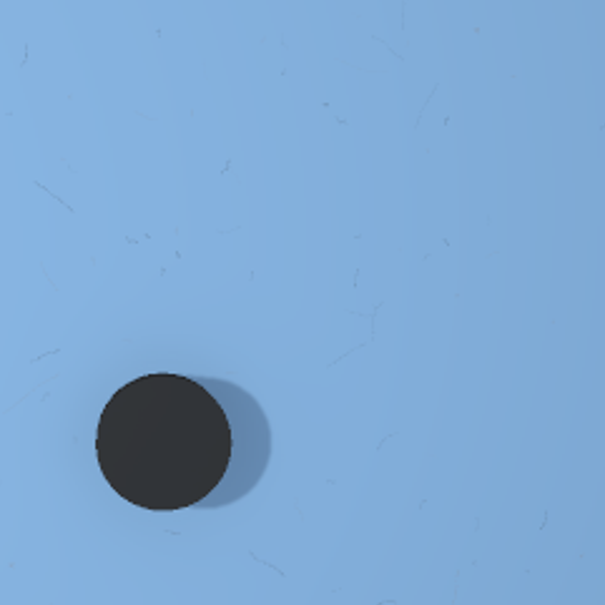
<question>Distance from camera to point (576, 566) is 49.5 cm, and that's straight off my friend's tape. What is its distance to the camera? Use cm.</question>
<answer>49.5 cm.</answer>
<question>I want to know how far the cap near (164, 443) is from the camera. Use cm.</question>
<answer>About 44.4 cm.</answer>
